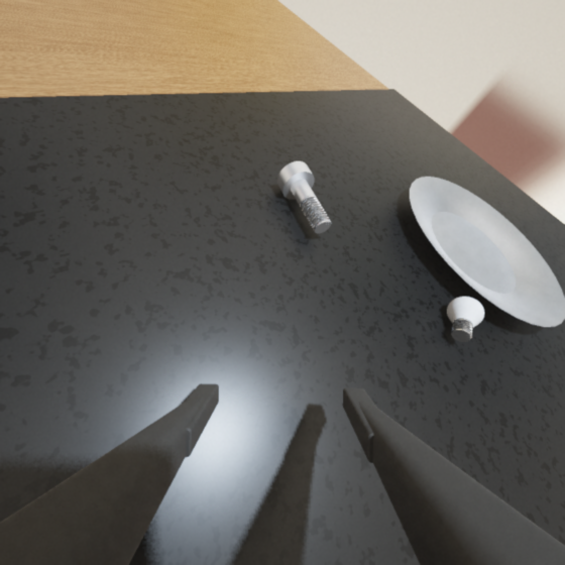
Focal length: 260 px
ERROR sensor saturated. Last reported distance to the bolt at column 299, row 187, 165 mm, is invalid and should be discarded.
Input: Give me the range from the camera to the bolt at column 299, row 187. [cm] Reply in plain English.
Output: The depth of the bolt at column 299, row 187 is 22.2 cm.
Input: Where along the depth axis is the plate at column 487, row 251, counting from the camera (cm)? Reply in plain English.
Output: The plate at column 487, row 251 sits 33.1 cm from the camera.
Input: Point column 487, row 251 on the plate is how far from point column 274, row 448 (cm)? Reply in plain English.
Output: Taking depth into account, point column 487, row 251 on the plate and point column 274, row 448 are 35.1 cm apart.
